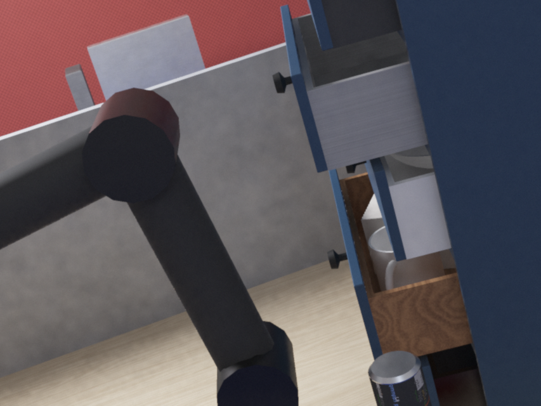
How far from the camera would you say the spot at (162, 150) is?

I'd estimate 916 mm.

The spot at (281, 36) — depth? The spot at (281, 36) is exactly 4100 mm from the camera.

Using the given value, 4100 mm.

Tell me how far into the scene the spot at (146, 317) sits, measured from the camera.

1690 mm.

